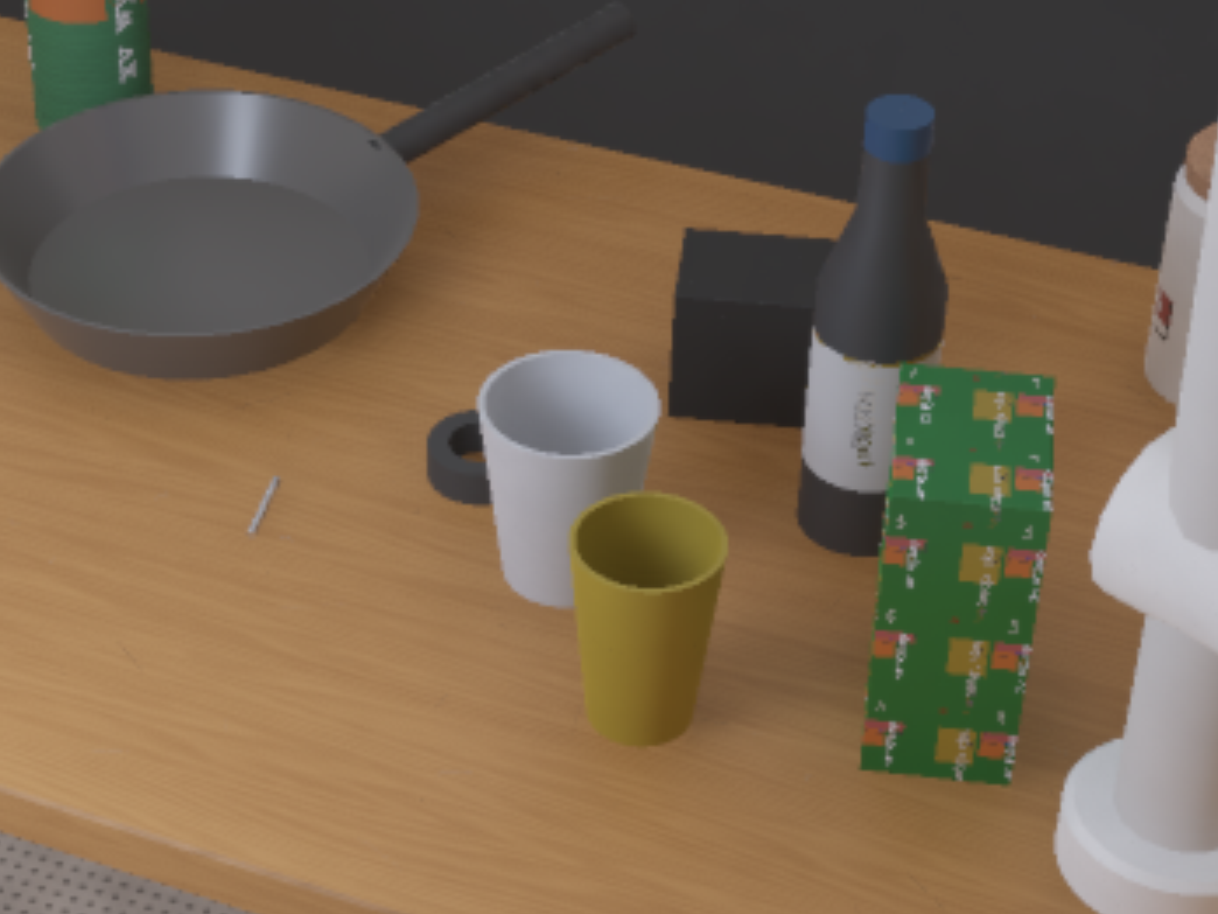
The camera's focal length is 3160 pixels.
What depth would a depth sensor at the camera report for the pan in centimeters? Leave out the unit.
176

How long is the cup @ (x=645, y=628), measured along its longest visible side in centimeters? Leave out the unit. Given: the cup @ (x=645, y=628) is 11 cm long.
11

